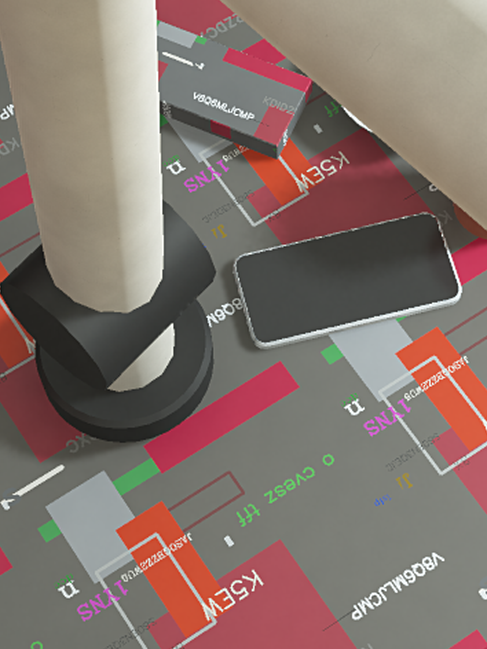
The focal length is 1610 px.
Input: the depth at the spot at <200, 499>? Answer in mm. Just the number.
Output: 1080
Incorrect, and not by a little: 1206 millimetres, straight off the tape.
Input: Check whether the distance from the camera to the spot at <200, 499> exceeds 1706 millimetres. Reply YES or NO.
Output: NO
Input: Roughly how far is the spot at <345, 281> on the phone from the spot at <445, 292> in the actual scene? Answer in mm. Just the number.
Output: 78
